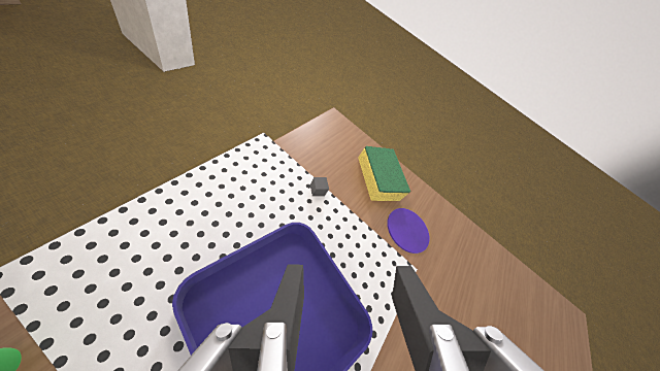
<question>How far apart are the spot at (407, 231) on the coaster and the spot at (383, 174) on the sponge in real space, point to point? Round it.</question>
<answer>roughly 12 cm</answer>
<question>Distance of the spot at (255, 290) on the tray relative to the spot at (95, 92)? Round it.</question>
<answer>roughly 171 cm</answer>
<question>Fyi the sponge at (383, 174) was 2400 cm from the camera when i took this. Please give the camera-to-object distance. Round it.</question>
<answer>It looks closer to 45 cm, so I'd double-check that 2400 cm.</answer>
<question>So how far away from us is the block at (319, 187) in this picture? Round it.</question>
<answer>roughly 40 cm</answer>
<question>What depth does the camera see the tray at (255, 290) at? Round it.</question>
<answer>roughly 30 cm</answer>
